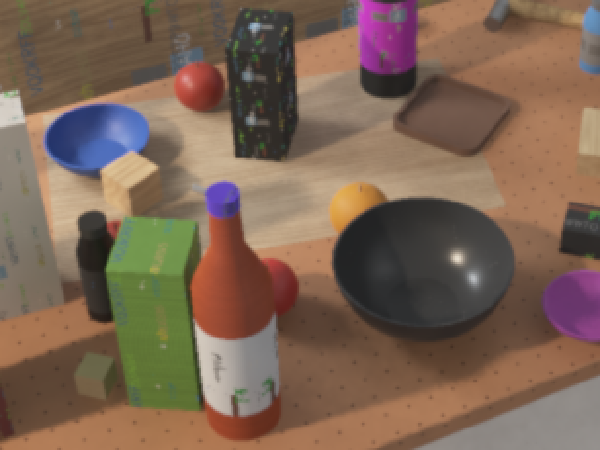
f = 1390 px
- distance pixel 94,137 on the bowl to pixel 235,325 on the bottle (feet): 1.8
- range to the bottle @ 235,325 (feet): 4.3
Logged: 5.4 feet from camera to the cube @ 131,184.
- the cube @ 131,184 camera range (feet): 5.4
